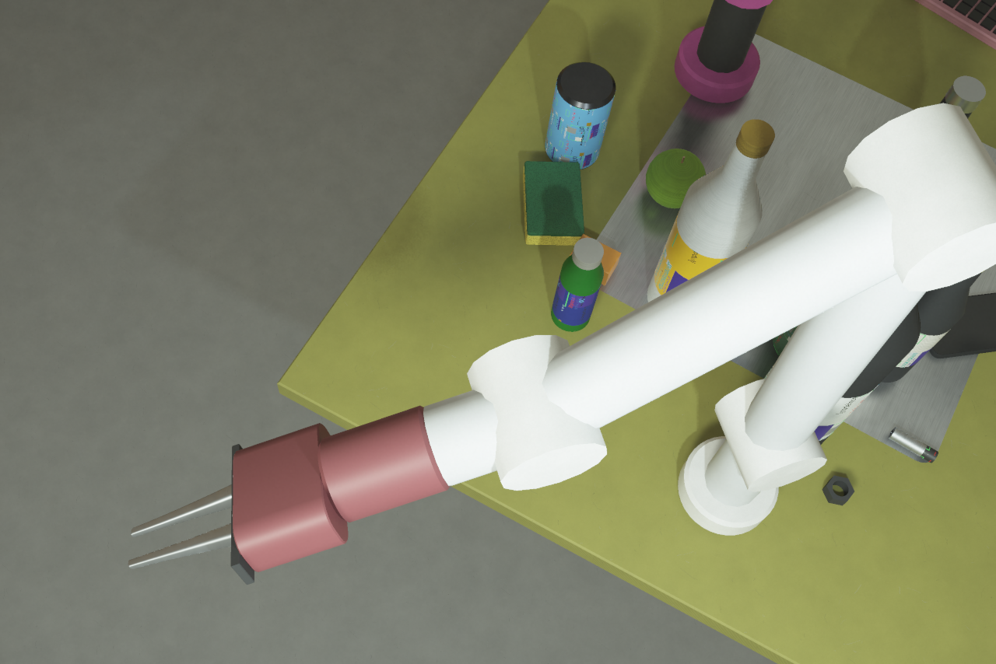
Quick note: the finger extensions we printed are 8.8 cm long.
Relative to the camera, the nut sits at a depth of 110.6 cm.
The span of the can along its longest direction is 11.7 cm.
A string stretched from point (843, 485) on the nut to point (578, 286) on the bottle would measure 34.5 cm.
